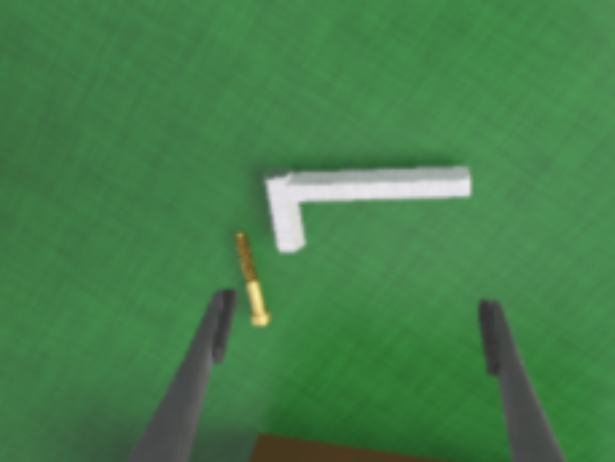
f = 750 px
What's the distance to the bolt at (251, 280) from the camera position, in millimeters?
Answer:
246 mm
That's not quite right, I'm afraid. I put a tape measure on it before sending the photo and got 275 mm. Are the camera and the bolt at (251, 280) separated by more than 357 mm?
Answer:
no
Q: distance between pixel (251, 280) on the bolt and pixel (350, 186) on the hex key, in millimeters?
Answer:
56 mm
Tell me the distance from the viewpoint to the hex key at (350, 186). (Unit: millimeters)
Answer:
243 mm
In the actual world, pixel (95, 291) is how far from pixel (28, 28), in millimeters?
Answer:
103 mm
